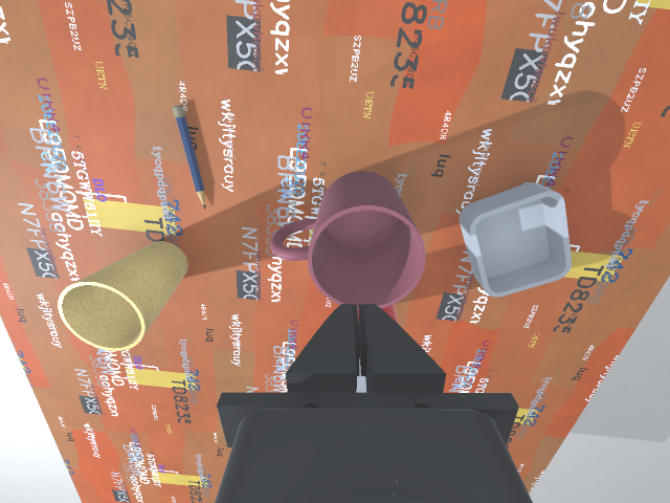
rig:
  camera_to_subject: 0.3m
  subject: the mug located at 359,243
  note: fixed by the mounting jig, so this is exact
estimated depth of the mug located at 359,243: 0.3m.
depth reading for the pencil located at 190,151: 0.266m.
